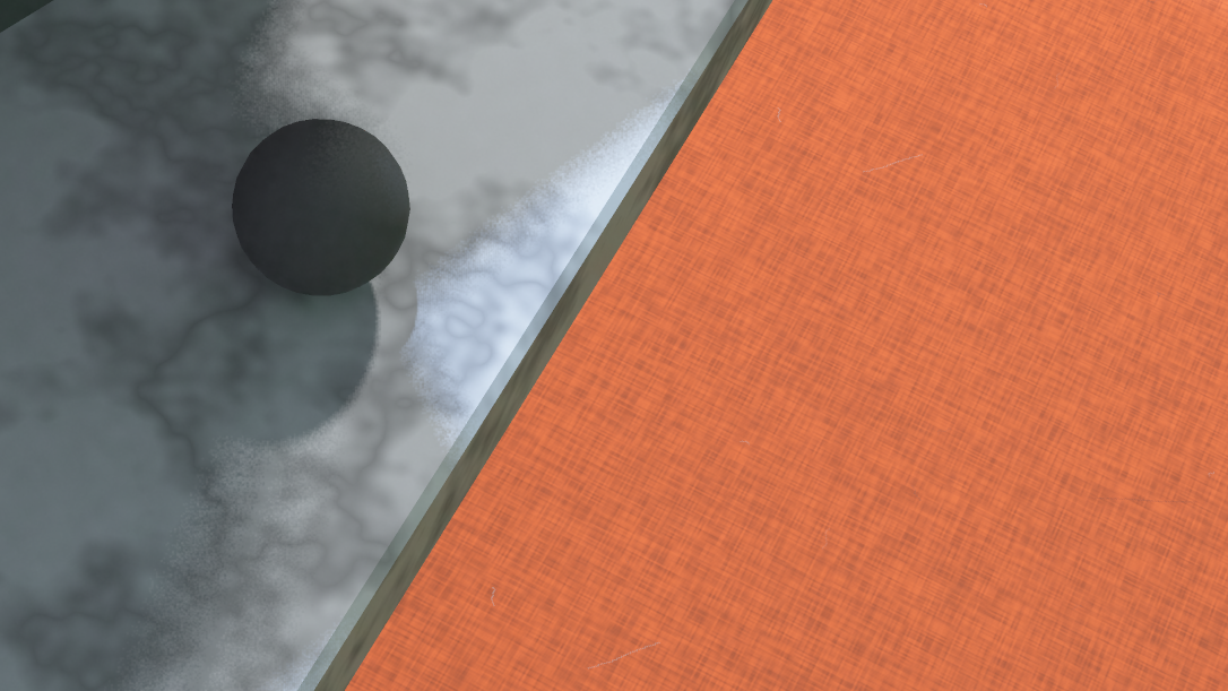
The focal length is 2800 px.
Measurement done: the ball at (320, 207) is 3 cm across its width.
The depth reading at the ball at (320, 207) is 47.3 cm.
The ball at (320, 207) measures 3 cm across.
